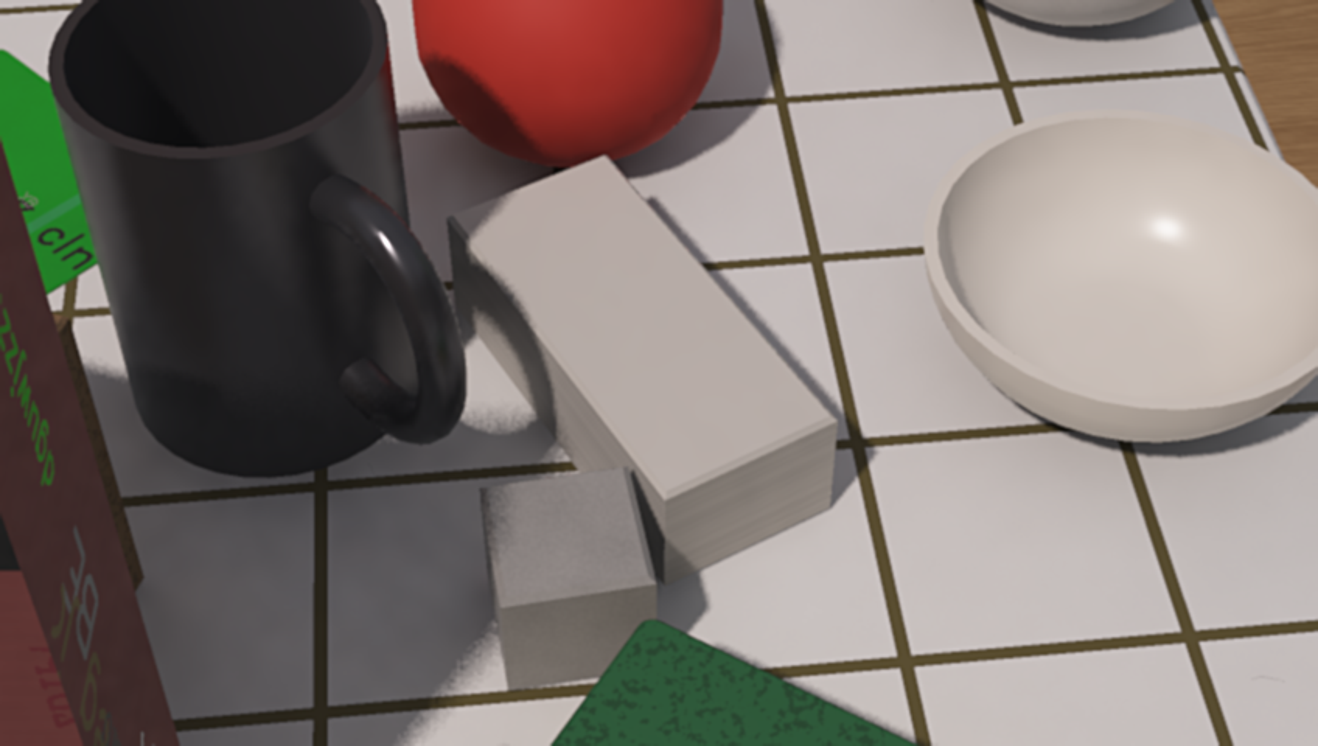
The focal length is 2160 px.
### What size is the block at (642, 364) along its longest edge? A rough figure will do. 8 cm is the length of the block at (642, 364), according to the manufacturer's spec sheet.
8 cm

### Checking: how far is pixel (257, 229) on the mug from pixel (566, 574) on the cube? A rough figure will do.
around 7 cm

